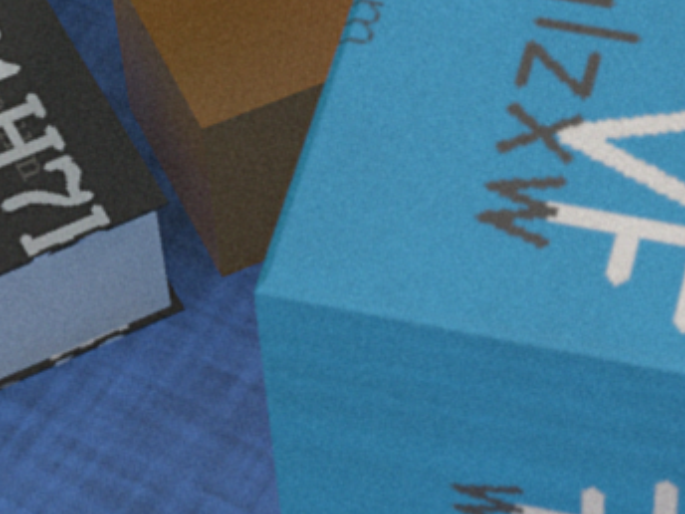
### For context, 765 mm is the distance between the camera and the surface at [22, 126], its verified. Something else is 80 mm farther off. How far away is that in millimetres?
Going by the figure you gave, it's 845 mm.

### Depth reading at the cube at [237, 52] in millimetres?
It's 756 mm away.

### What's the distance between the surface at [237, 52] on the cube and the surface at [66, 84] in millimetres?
Straight line: 44 mm.

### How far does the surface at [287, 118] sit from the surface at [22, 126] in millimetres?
I get 63 mm.

